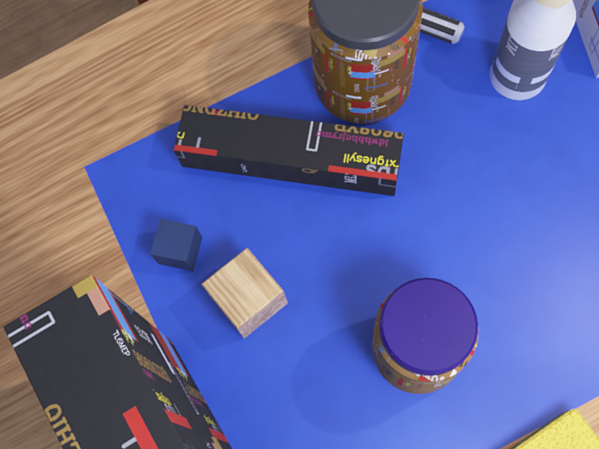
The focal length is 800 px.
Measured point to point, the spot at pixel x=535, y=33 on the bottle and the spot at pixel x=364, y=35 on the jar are 136 millimeters apart.
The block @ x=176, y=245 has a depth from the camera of 657 millimeters.
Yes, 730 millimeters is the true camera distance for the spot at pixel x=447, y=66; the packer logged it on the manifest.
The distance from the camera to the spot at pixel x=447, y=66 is 730 millimeters.
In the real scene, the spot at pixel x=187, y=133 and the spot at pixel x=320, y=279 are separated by 168 millimeters, point to point.
